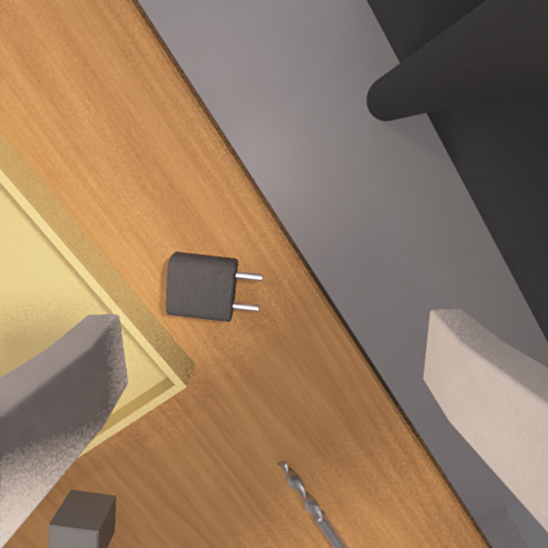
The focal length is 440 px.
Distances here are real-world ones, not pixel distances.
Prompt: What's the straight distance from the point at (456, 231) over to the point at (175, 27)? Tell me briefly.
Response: Somewhere around 0.75 m.

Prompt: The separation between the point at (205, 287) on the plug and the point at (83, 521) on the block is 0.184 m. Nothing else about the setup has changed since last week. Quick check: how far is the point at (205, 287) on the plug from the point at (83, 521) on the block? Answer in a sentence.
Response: I get 0.184 m.

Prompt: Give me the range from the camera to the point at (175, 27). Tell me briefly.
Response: 0.917 m from the camera.

